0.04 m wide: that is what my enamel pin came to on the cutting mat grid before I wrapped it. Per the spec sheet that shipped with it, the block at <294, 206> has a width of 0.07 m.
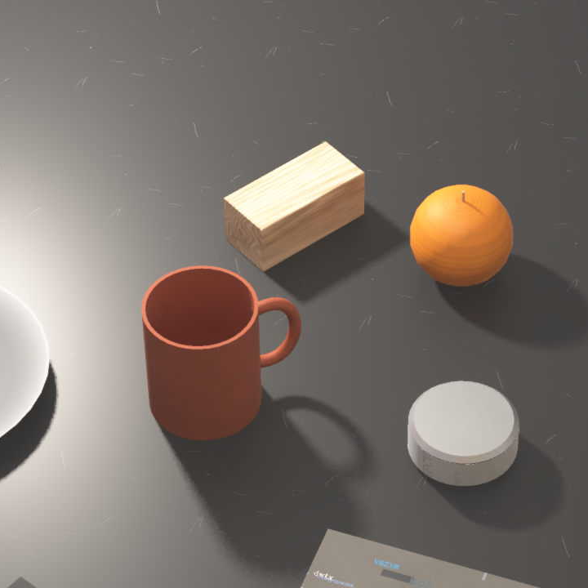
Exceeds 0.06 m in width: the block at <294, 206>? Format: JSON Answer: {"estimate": true}
